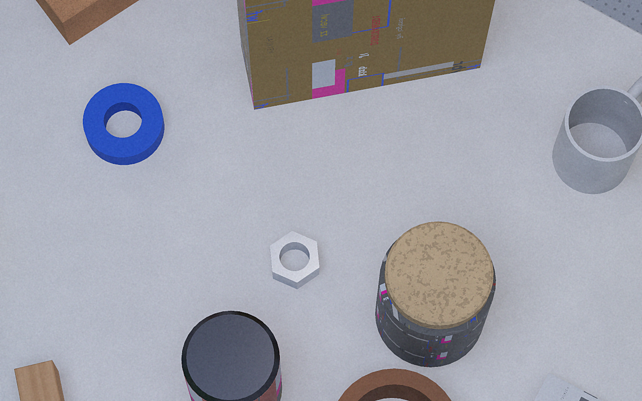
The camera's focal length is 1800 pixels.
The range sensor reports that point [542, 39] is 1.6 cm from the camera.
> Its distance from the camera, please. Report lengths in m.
1.6 cm can't be right. It looks like about 1.55 m.
